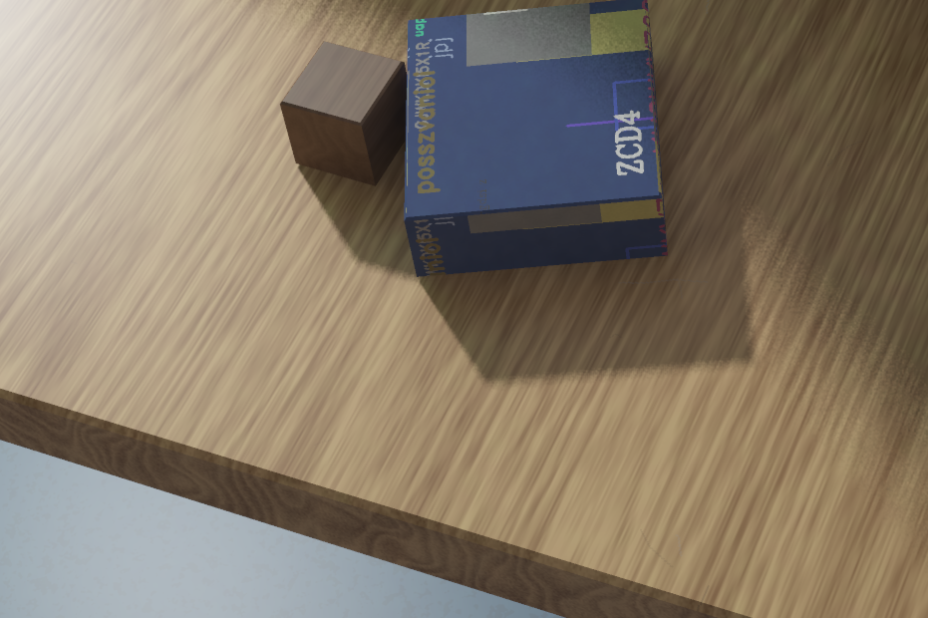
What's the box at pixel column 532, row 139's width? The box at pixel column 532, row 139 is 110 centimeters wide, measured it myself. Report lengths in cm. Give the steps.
110 centimeters can't be right, so I'll go by the picture.
Distance ≈ 75.2 cm
Endpoints: (406, 147), (657, 126)
Apparent span = √((657 − 406)² + (147 − 126)²) = 252 px
Focal length ≈ 2450 px
Actual span = distance × apparent span ÷ focal length = 75.2 × 252 ÷ 2450 = 7.7 cm
